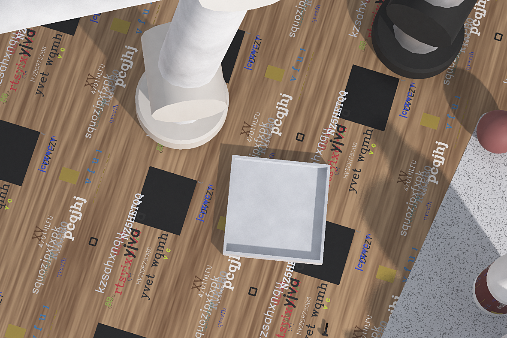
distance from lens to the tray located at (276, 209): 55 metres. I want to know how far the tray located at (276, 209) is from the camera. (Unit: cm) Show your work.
55 metres can't be right, so I'll go by the picture.
Actual size ≈ 12.7 cm
Edges: (227, 205), (326, 214)
Size in pixels = √((326 − 227)² + (214 − 205)²) = 99 px
Focal length ≈ 1570 px
Depth = focal length × actual size ÷ size in pixels = 1570 × 12.7 ÷ 99 = 201.4 cm
